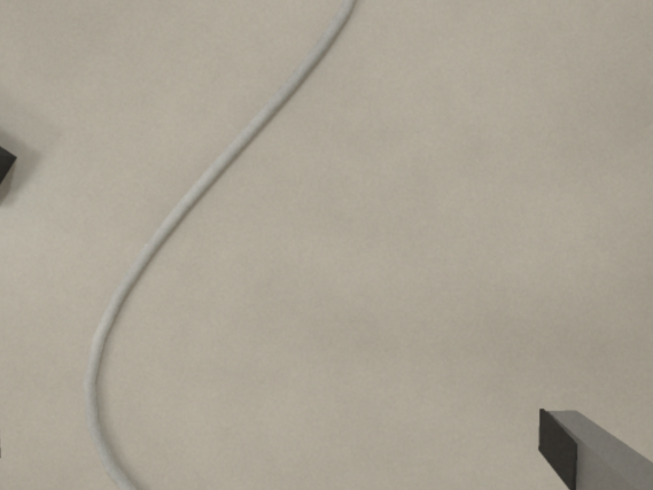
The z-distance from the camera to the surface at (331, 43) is 9 inches.
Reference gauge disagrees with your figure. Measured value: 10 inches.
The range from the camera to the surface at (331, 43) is 10 inches.
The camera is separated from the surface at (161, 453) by 11 inches.
